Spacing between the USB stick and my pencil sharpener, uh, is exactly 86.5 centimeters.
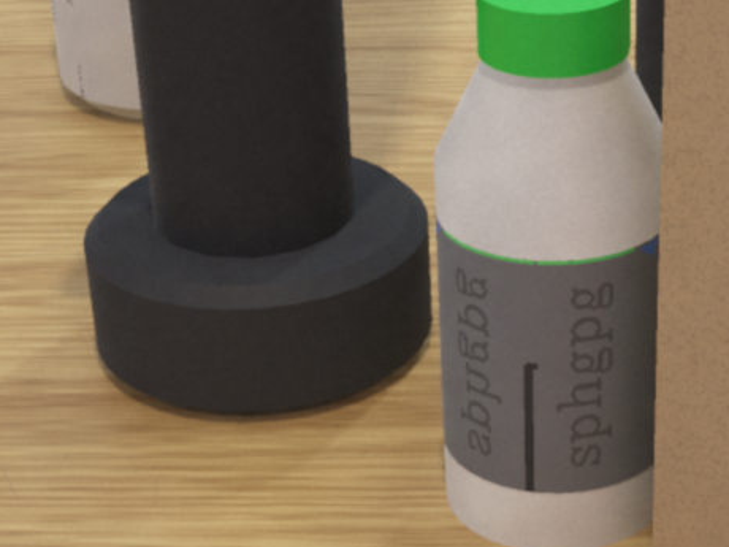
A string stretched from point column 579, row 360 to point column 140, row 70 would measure 13.3 centimeters.
